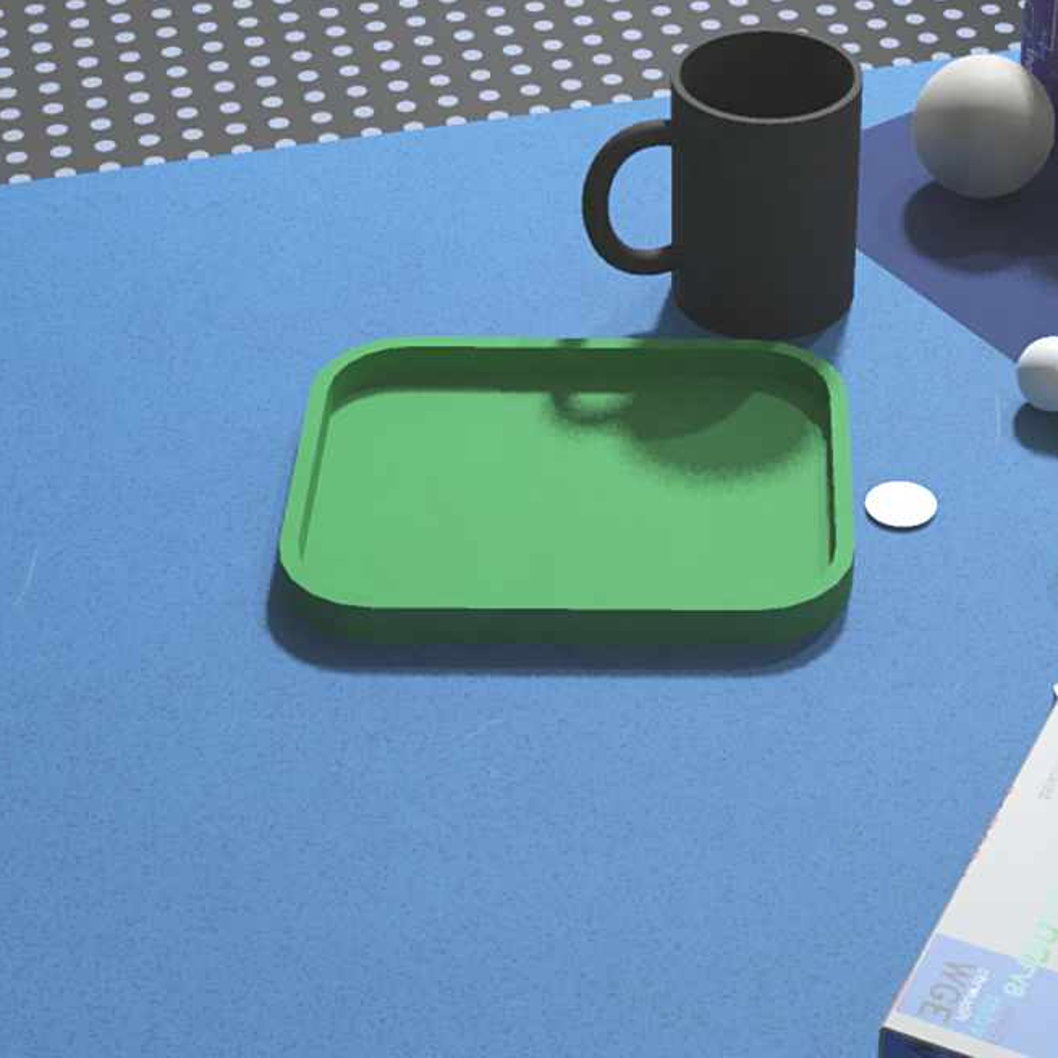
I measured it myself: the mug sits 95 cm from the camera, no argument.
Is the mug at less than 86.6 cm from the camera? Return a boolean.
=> false
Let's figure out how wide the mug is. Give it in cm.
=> 9.2 cm
